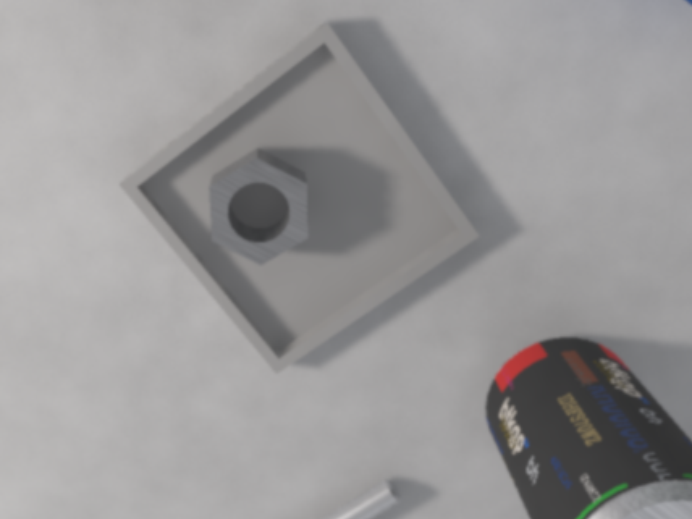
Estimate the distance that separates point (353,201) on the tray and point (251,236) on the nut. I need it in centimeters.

4.6cm

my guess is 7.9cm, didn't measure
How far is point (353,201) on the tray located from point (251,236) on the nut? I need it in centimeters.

4.6cm

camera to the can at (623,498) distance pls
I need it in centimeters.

28.5cm

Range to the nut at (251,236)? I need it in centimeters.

35.4cm

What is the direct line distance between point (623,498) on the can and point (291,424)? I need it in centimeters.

16.2cm

